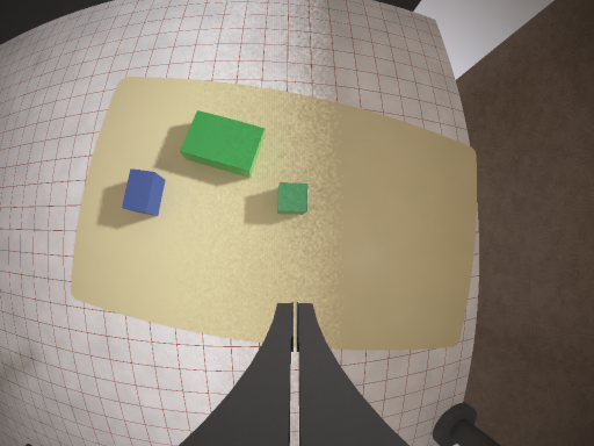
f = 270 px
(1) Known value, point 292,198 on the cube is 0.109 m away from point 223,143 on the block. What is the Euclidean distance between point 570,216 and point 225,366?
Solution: Straight line: 0.677 m.
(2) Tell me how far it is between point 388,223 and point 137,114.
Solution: It comes to 0.401 m.
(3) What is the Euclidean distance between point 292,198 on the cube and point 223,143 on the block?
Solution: Using the given value, 0.109 m.
